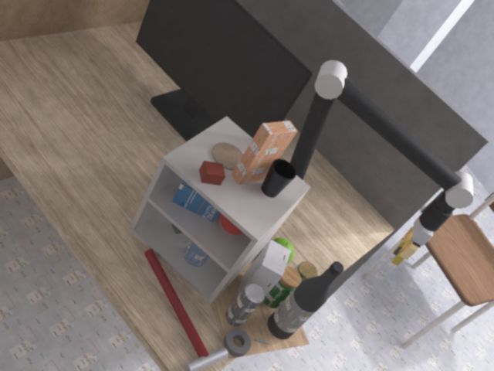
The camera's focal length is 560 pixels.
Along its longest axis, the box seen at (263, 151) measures 19 cm.
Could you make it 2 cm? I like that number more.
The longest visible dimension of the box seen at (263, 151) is 19 cm.
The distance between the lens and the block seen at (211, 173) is 127 cm.
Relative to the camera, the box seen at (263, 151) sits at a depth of 127 cm.
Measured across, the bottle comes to 7 cm.
